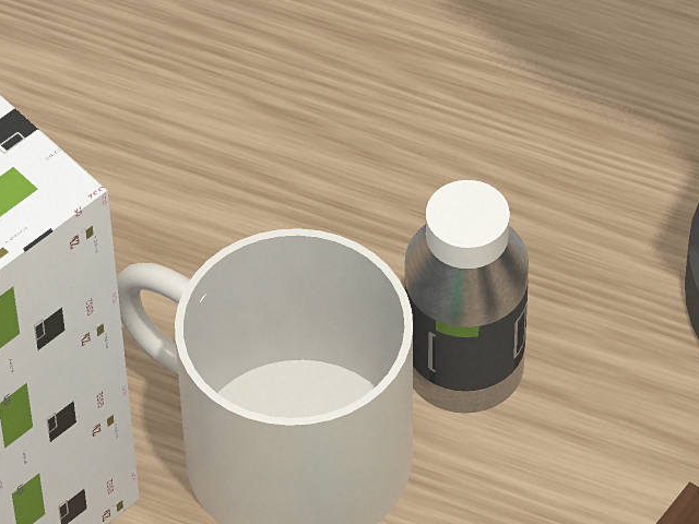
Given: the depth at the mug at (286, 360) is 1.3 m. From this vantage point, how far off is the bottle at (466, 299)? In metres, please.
1.24

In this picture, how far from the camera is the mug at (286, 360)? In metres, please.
1.3

